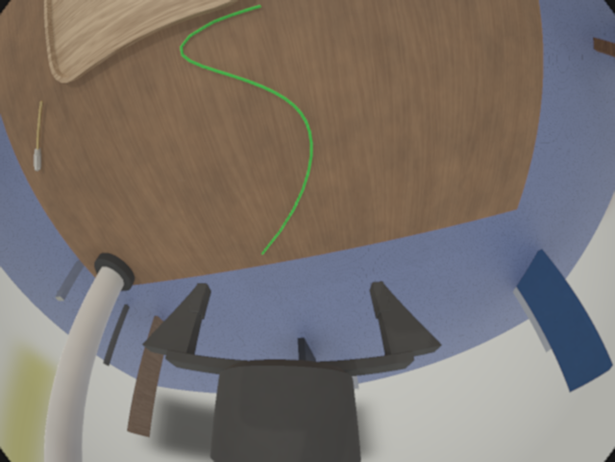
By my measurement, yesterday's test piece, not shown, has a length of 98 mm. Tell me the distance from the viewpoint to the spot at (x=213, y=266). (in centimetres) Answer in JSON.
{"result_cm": 34.5}
